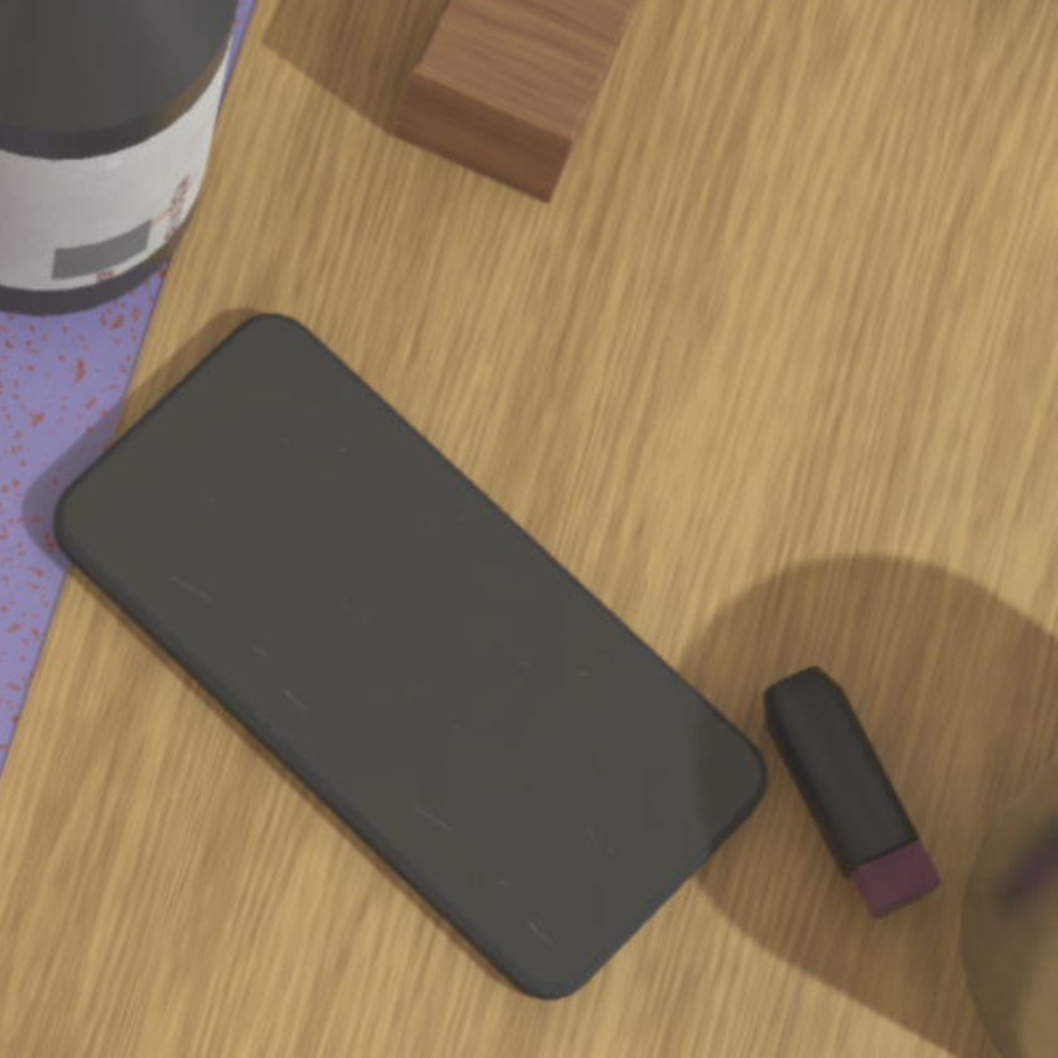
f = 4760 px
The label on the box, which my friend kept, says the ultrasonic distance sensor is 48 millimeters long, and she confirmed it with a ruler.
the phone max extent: 141 millimeters
